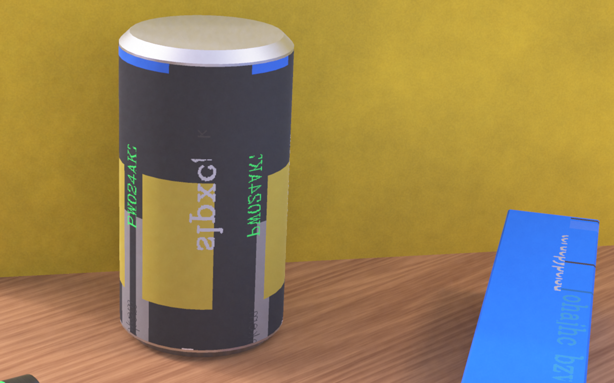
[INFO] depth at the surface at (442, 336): 545 mm
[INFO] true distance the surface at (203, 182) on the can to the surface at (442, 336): 125 mm
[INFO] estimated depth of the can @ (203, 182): 490 mm
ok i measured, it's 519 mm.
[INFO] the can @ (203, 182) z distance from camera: 519 mm
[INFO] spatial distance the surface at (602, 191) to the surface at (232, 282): 229 mm
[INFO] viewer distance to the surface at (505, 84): 643 mm
